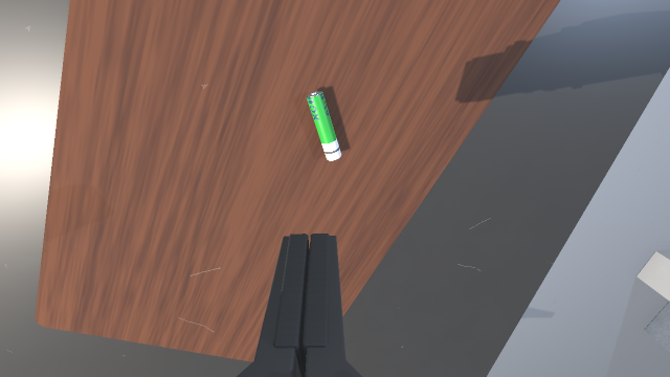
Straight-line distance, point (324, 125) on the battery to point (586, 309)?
207 centimetres
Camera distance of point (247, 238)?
24.1 centimetres
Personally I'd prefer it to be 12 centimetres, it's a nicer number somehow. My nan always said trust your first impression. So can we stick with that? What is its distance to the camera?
24.1 centimetres
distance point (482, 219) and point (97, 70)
28.8 centimetres
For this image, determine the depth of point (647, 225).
138.6 centimetres
